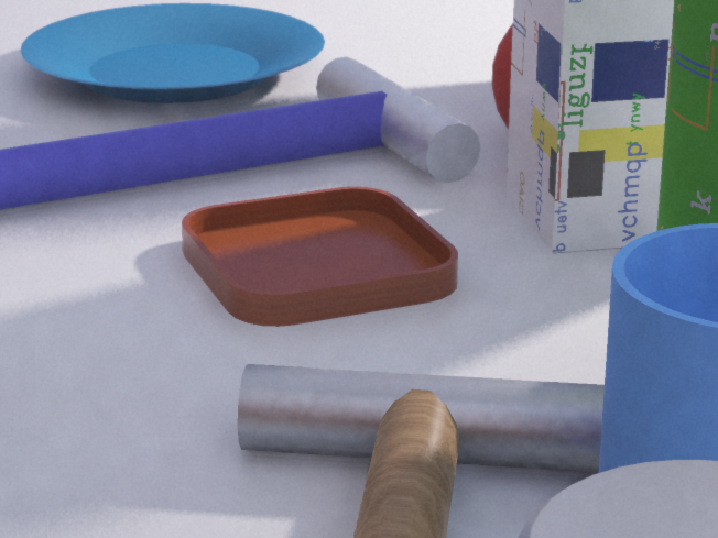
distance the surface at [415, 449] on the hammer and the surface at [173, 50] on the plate ~48 cm
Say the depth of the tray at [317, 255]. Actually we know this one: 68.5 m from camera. It looks closer to 68.5 cm, so I'd double-check that 68.5 m.
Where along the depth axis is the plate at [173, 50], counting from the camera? ~93.6 cm
